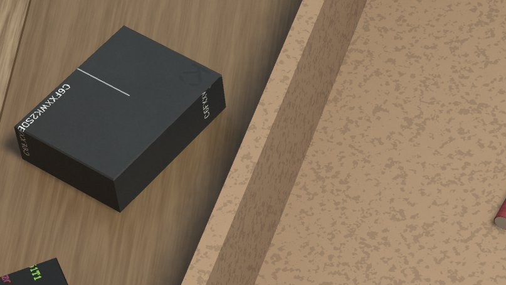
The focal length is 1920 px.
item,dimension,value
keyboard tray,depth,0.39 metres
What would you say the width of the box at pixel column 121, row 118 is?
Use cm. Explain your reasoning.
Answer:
Distance from the camera ≈ 107.1 cm
Endpoints: (58, 178), (182, 54)
Size in the image = √((182 − 58)² + (178 − 54)²) = 175 px
Physical size = distance from the camera × size in the image ÷ focal length = 107.1 × 175 ÷ 1920 = 9.8 cm
